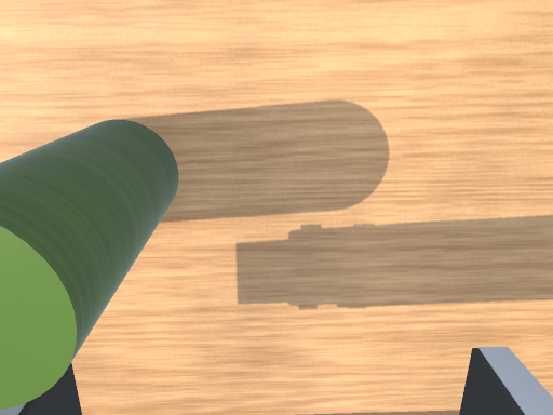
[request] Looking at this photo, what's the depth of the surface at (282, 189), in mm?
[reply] 124 millimetres.
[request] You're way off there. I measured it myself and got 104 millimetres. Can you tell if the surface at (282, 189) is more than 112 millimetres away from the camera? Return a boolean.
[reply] False
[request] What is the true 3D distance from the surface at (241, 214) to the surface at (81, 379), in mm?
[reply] 69 millimetres.
